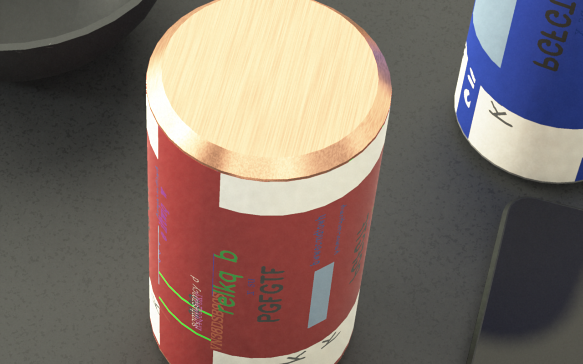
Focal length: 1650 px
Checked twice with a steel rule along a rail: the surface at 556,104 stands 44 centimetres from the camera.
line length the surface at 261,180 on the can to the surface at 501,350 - 11.2 centimetres
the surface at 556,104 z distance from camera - 44 centimetres
